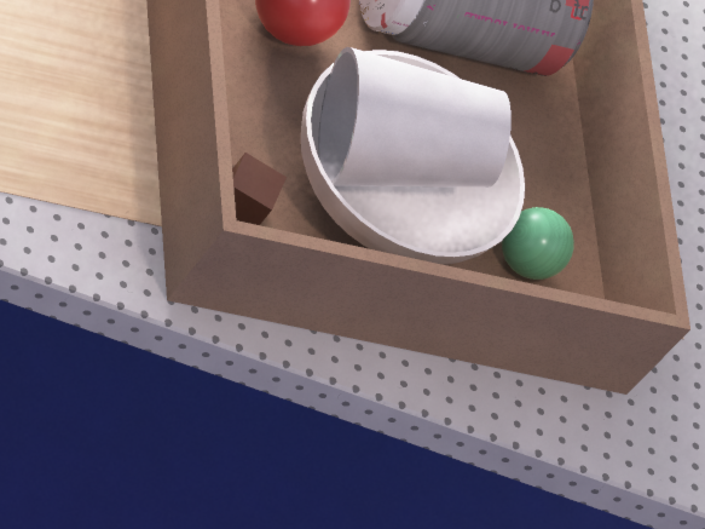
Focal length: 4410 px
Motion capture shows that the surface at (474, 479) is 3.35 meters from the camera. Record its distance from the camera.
3.35 meters
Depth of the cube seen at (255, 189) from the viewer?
2.53 meters
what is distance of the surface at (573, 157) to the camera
2.7 meters
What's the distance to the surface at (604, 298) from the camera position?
2.65 meters
